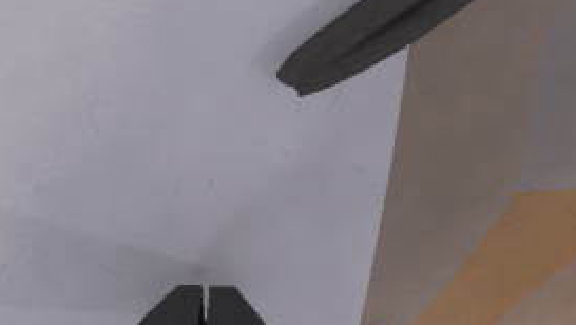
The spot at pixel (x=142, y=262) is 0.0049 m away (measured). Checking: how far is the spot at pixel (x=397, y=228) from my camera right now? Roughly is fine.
about 0.13 m
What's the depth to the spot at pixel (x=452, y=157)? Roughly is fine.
about 0.12 m
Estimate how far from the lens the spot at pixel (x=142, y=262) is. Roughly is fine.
It looks closer to 0.12 m, so I'd double-check that 0.0049 m.
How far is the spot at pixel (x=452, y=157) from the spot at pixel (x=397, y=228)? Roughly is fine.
about 0.02 m
